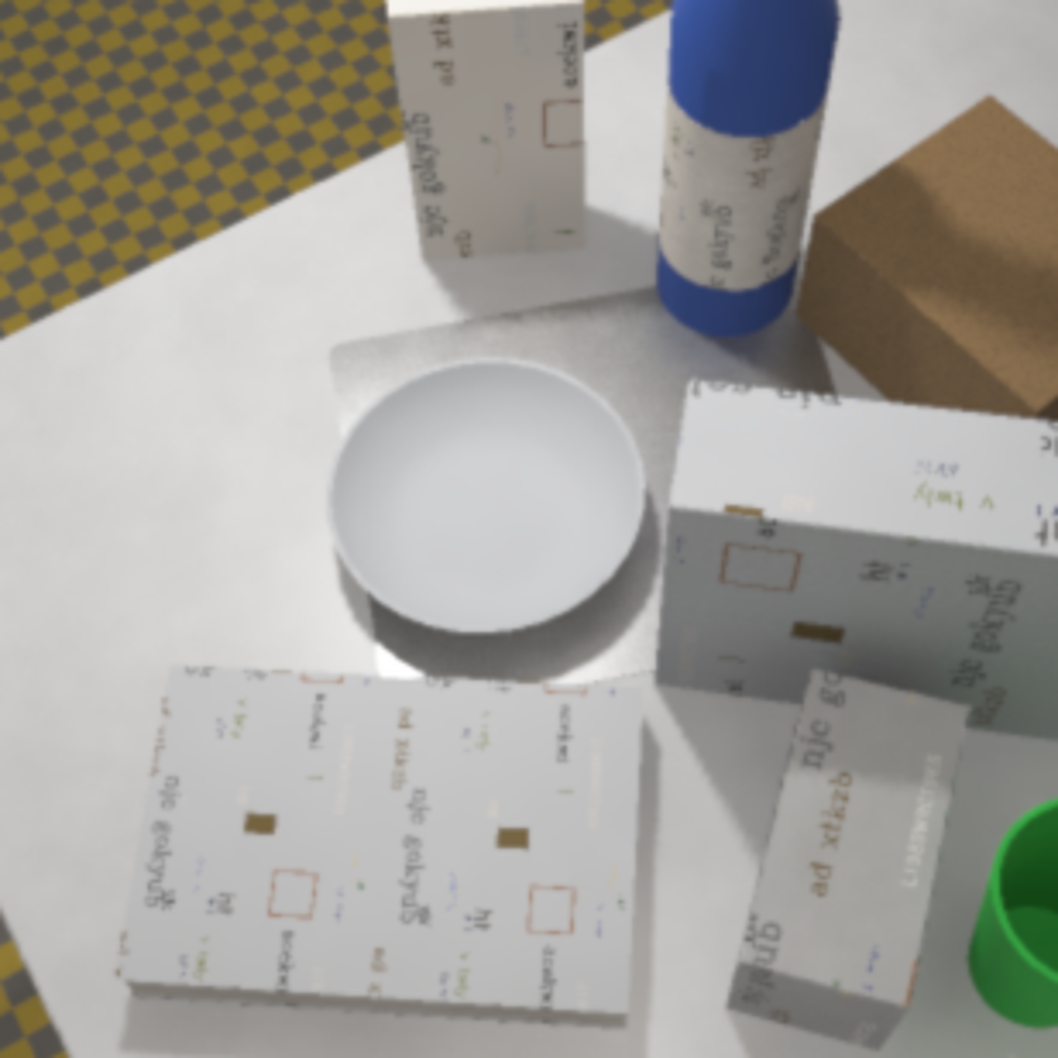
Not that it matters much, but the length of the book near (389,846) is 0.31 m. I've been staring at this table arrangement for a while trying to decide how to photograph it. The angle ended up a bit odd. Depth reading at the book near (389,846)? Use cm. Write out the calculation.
Physical size = 31.0 cm (from the question)
Endpoints: (142, 826), (632, 859)
Apparent size = √((632 − 142)² + (859 − 826)²) = 491 px
Focal length ≈ 1650 px
Depth = focal length × physical size / apparent size = 1650 × 31.0 / 491 = 104.2 cm
